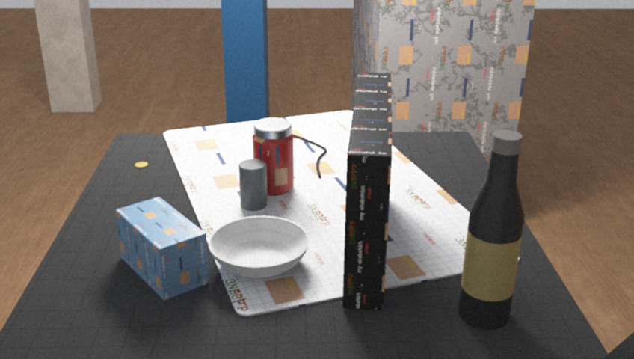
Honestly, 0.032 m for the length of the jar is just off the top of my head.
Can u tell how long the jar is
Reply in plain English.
The span of the jar along its longest direction is 0.121 m.
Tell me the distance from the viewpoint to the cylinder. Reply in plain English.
The z-distance from the camera to the cylinder is 1.048 m.
